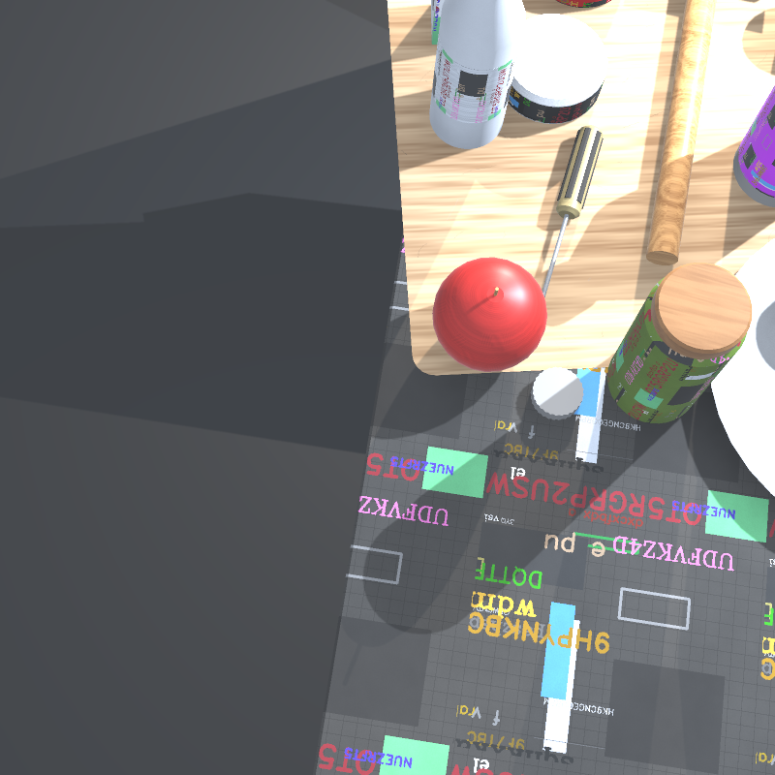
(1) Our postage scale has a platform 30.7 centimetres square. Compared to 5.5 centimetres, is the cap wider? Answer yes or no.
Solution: no
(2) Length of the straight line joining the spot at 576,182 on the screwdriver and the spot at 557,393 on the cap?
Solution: 17.2 centimetres
